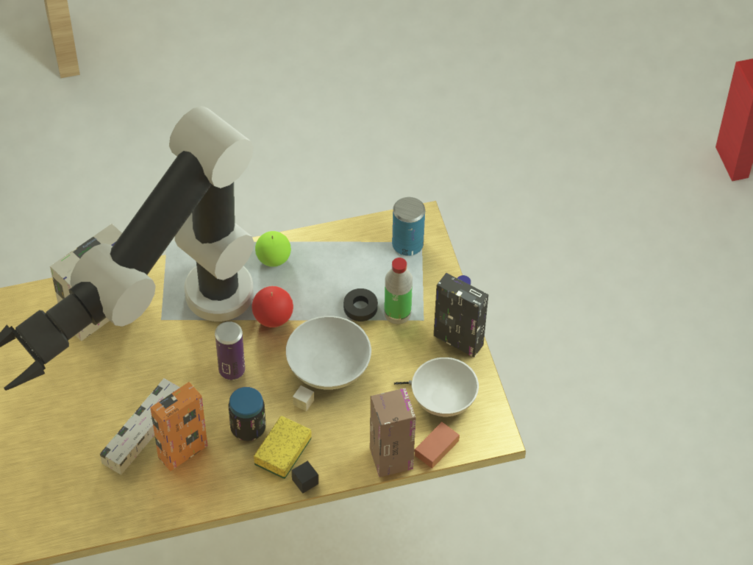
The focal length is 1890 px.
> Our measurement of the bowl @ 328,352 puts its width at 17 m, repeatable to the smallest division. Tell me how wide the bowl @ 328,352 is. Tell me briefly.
17 m can't be right. It looks like about 17 cm.
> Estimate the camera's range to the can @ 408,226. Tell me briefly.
The can @ 408,226 sits about 385 cm away.
